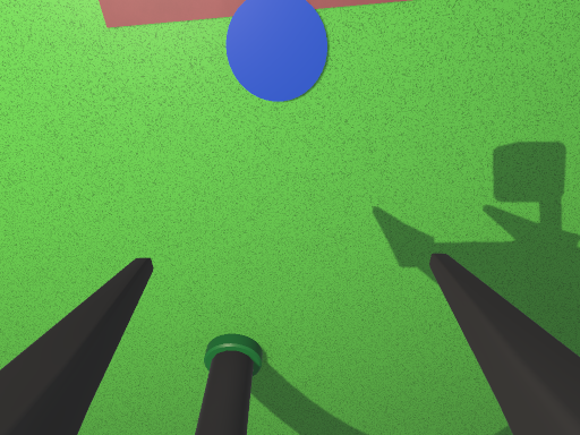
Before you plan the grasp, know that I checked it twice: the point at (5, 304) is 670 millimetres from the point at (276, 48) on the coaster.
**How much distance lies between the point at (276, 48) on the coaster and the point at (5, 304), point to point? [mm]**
It comes to 670 millimetres.

